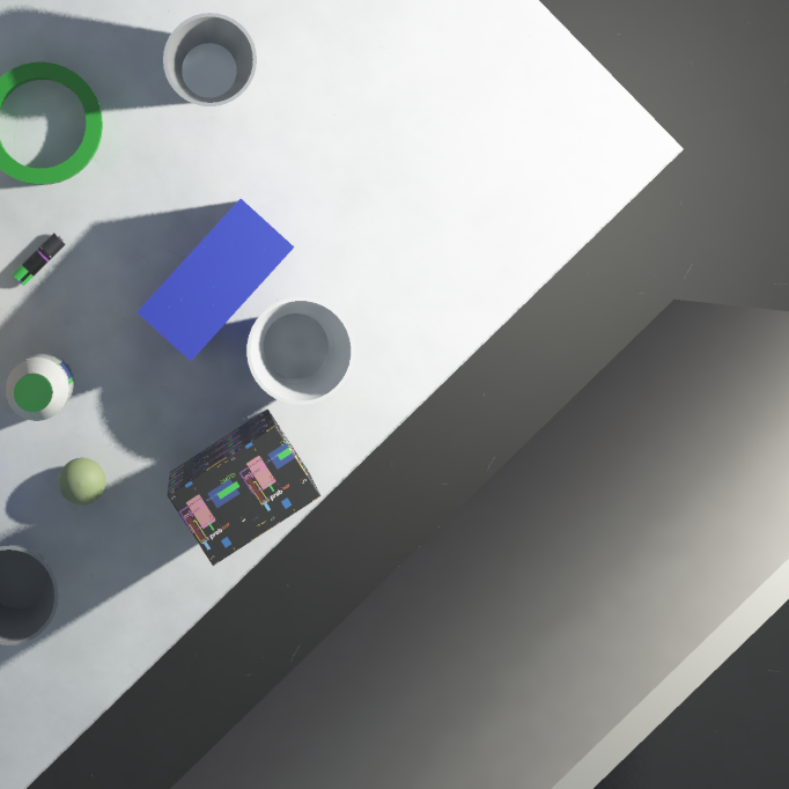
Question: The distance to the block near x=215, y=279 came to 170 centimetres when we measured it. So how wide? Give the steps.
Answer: Depth = 170.0 cm (your figure)
Edges: (188, 255), (242, 304)
Apparent size = sqrt((242 - 188)**2 + (304 - 255)**2) = 73 px
Focal length ~ 2160 px
Physical size = depth * apparent size / focal length = 170.0 * 73 / 2160 = 5.7 cm
